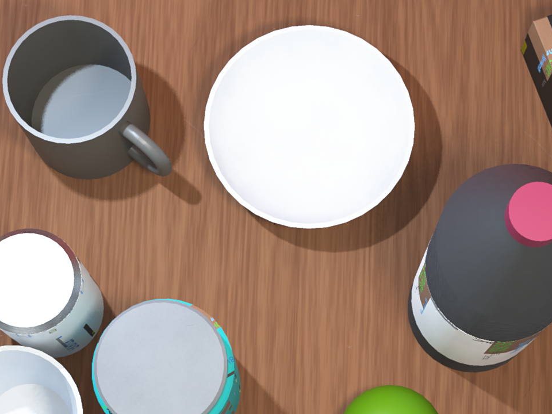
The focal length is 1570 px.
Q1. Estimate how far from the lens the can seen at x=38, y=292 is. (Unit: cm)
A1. Approximately 95.9 cm

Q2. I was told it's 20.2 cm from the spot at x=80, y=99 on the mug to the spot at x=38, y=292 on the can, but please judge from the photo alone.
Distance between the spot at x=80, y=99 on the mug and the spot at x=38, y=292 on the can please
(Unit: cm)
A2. Approximately 19.7 cm

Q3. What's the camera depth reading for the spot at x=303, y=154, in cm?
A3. Approximately 109.7 cm

